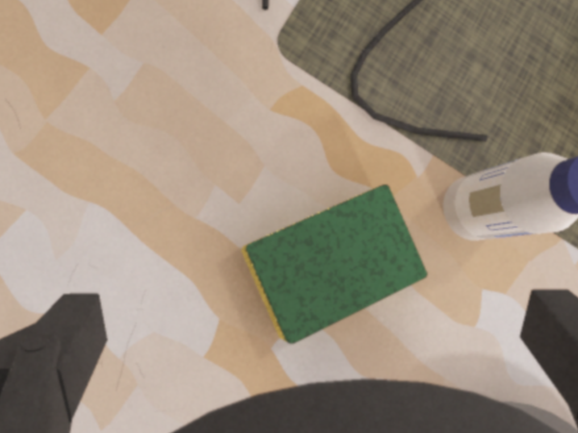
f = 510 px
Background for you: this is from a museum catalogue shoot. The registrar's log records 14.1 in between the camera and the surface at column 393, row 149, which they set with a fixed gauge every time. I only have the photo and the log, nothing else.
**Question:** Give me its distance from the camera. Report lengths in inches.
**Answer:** 14.1 in.

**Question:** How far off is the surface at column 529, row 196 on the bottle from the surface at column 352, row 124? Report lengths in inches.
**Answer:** 4.8 in.

